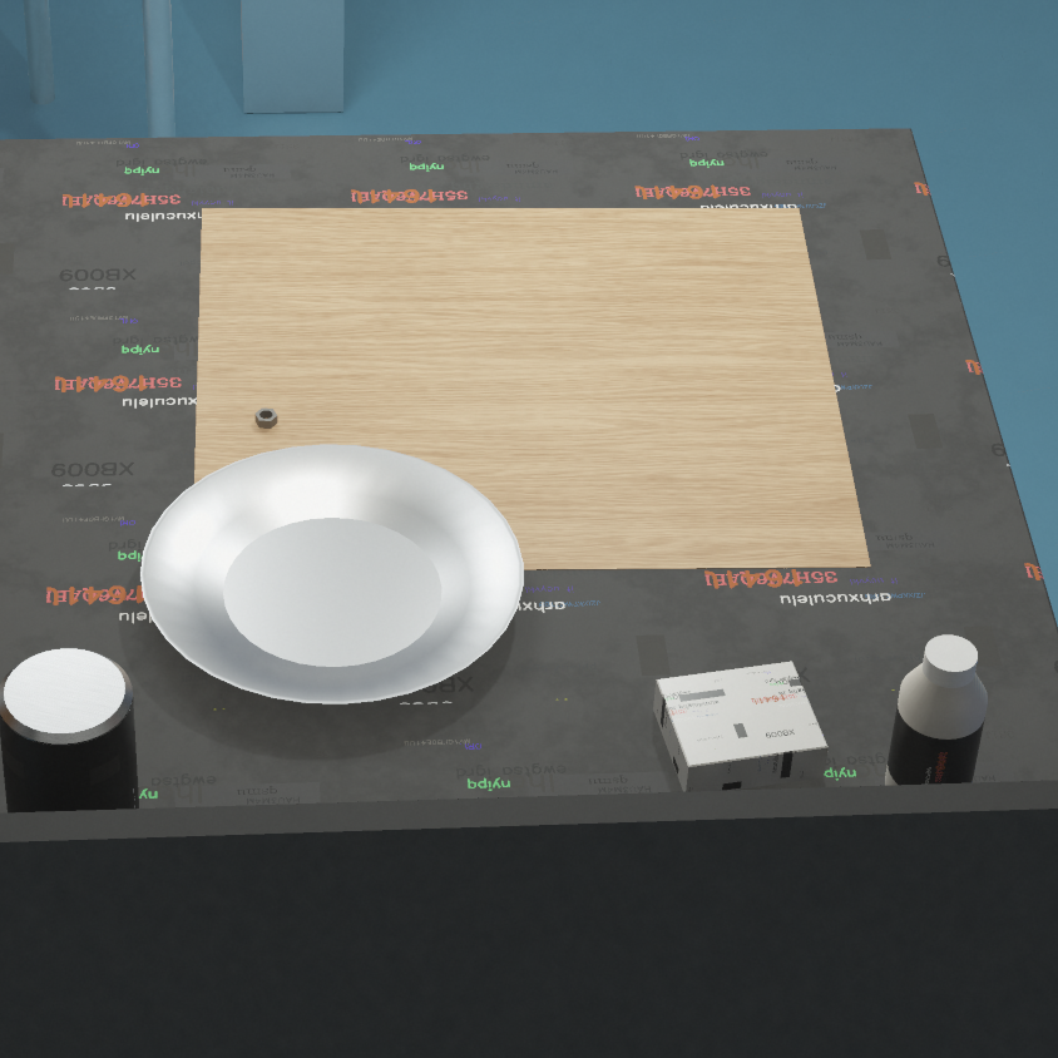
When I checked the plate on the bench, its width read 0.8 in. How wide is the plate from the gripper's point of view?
It looks closer to 0.8 feet, so I'd double-check that 0.8 in.
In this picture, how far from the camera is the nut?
The nut sits about 6.9 feet away.
